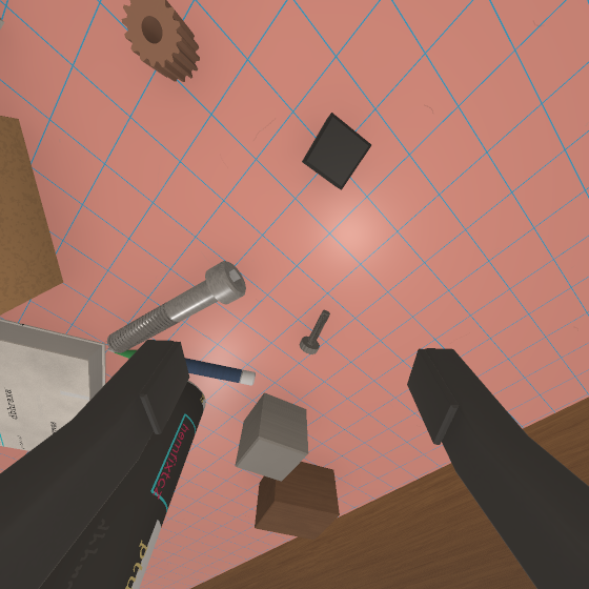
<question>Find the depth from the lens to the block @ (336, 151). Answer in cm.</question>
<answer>~11.9 cm.</answer>
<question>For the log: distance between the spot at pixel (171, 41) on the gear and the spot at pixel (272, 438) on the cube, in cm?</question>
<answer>~22.7 cm.</answer>
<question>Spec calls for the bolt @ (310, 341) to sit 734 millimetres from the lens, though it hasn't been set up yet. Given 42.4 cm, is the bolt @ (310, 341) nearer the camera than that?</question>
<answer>Yes.</answer>
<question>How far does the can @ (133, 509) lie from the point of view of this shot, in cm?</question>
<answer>~13.4 cm.</answer>
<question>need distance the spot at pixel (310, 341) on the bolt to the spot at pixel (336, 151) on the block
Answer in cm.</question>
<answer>~12 cm.</answer>
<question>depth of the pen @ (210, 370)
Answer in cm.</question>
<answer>~19.9 cm.</answer>
